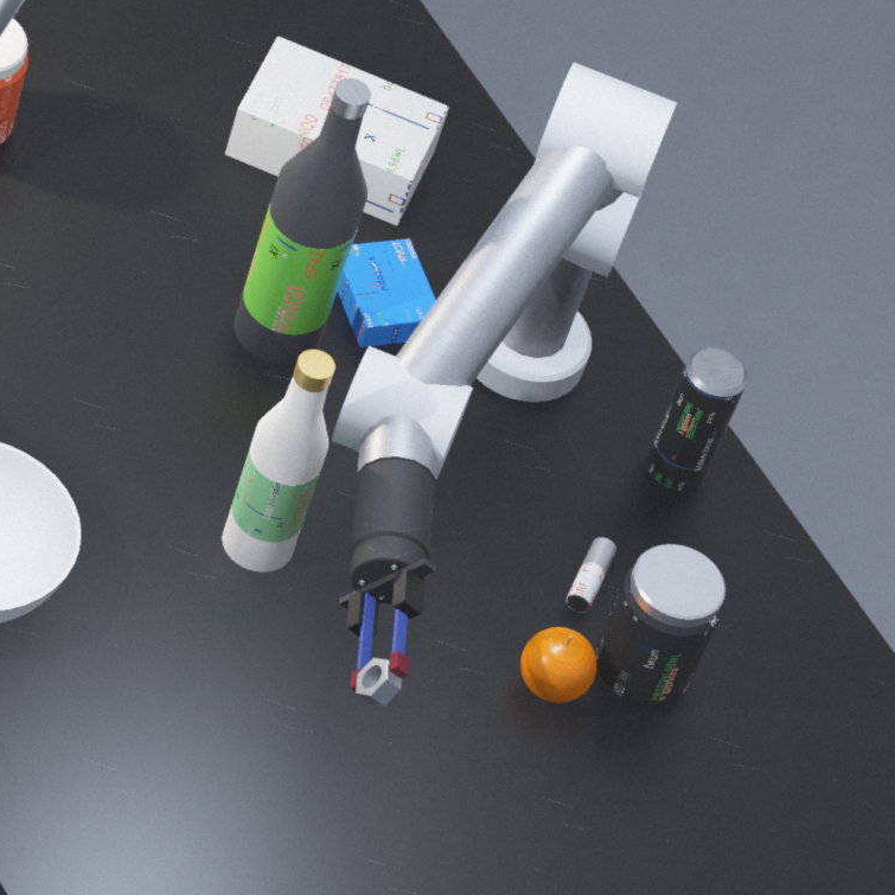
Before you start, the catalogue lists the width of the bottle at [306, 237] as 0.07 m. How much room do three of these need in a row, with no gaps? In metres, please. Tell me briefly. Going by the figure you gave, it's 0.21 m.
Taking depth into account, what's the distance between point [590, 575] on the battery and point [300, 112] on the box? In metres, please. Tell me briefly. Straight line: 0.49 m.
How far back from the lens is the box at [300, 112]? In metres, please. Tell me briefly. 3.91 m.
